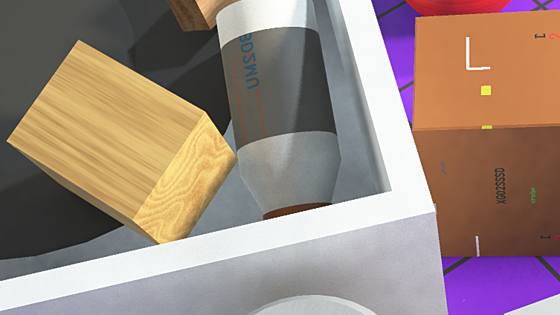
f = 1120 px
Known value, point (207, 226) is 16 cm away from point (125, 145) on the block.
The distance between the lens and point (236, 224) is 58 cm.
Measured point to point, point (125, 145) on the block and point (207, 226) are 16 cm apart.
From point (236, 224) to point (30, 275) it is 17 cm.
